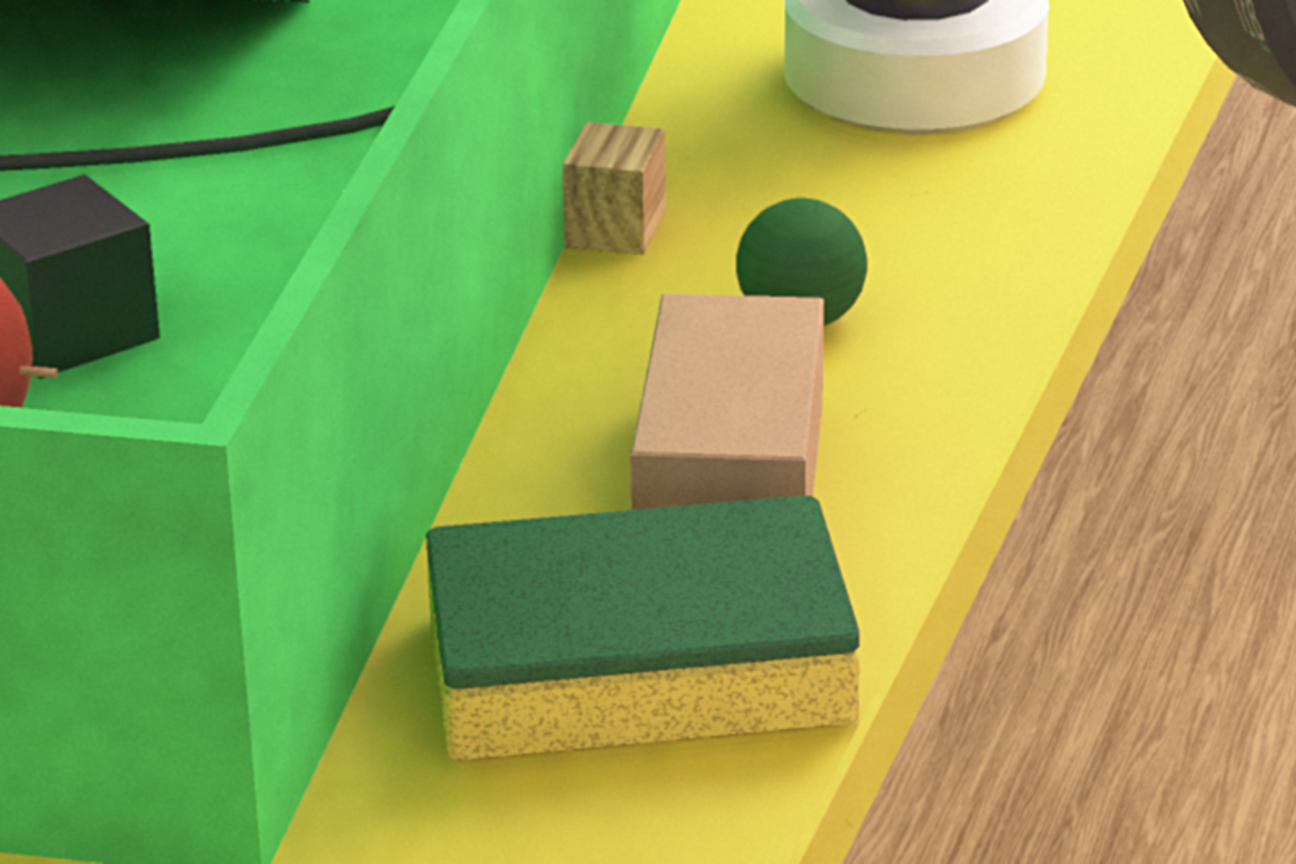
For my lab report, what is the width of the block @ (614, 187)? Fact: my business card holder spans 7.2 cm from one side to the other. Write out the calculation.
Depth ≈ 112.2 cm
Endpoints: (564, 188), (665, 188)
Apparent size = 665 - 564 = 101 px
Focal length ≈ 3590 px
Real size = depth × apparent size / focal length = 112.2 × 101 / 3590 = 3.2 cm
